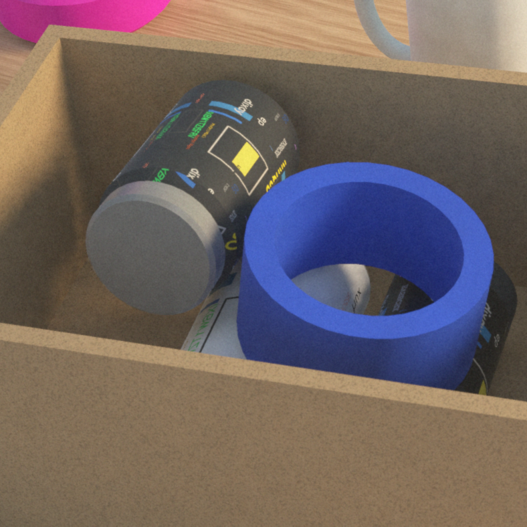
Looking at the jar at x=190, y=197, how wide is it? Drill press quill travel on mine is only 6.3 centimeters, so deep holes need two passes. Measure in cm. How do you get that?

Distance ≈ 84.3 cm
Edges: (137, 151), (243, 238)
Size in pixels = sqrt((243 - 137)^2 + (238 - 151)^2) = 137 px
Focal length ≈ 2030 px
True size = distance * size in pixels / focal length = 84.3 * 137 / 2030 = 5.7 cm
